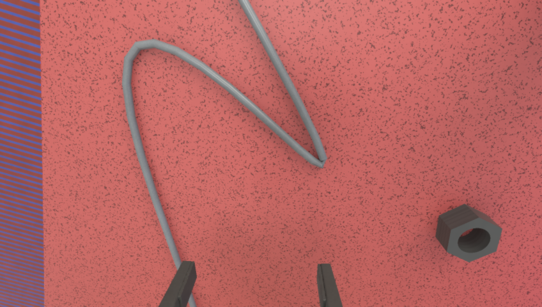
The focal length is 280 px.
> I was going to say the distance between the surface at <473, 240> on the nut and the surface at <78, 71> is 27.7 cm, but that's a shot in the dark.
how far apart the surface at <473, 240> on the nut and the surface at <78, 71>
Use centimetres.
~29.3 cm
